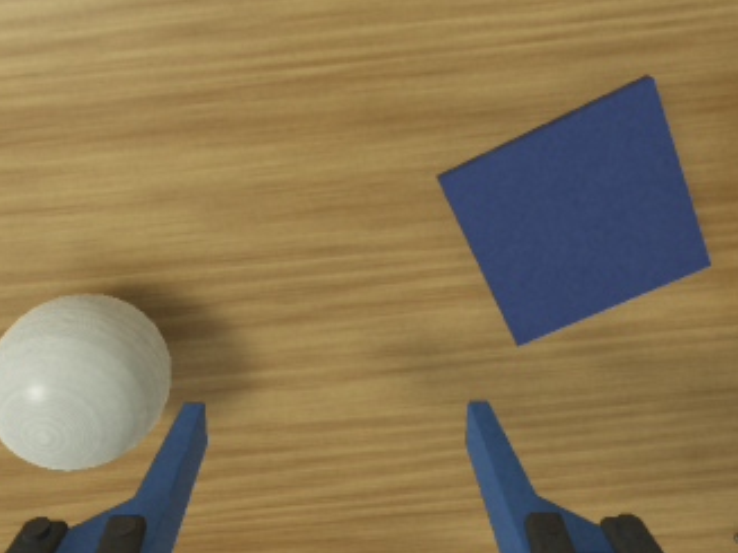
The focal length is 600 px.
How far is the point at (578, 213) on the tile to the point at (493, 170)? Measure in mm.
34mm.
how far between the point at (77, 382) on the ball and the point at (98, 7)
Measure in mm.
113mm.
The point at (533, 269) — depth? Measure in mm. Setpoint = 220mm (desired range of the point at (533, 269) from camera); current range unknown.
215mm.
